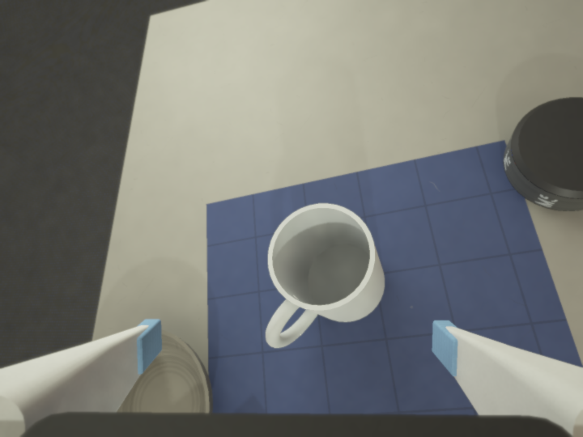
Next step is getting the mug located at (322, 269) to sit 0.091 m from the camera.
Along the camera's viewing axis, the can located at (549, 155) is 0.279 m out.
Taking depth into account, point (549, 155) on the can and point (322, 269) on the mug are 0.196 m apart.
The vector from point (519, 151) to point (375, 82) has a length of 0.159 m.
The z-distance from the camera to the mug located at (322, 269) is 0.332 m.
